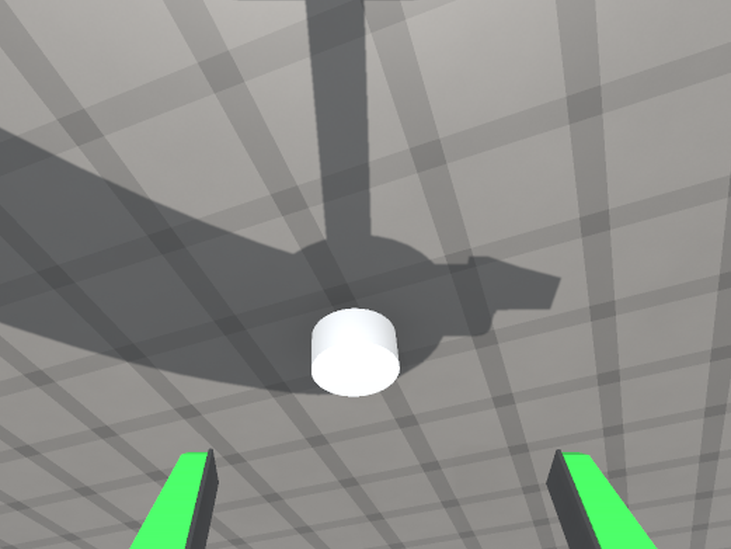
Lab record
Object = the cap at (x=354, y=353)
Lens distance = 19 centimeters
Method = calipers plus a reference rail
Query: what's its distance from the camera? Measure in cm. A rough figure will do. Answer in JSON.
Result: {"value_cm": 19}
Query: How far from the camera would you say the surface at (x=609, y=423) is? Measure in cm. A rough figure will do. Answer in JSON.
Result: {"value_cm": 26}
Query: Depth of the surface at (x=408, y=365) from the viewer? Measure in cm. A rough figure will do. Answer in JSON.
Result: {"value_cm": 22}
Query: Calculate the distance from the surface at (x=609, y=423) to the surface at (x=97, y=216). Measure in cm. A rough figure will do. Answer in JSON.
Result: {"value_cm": 22}
